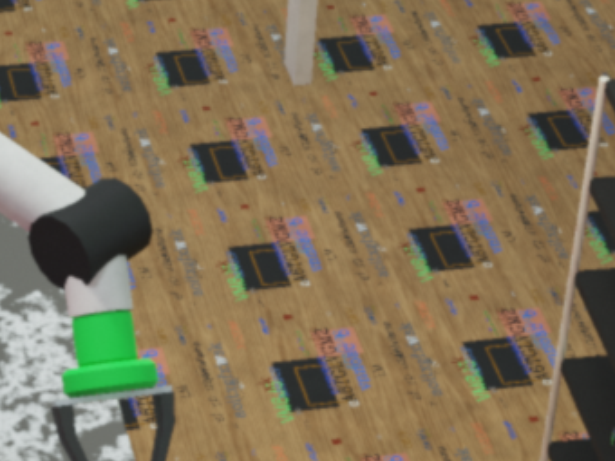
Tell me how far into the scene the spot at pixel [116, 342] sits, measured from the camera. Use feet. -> It's 6.9 ft away.
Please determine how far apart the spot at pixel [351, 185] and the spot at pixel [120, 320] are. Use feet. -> Straight line: 7.2 ft.
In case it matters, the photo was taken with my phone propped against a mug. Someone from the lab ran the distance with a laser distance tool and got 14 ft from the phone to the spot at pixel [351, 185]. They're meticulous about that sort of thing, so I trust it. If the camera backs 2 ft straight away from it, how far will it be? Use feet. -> That would be 16 ft.
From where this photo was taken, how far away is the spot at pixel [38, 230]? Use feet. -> That's 6.9 ft.
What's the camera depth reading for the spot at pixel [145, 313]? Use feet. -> That's 12.9 ft.
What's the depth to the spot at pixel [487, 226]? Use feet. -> It's 13.7 ft away.
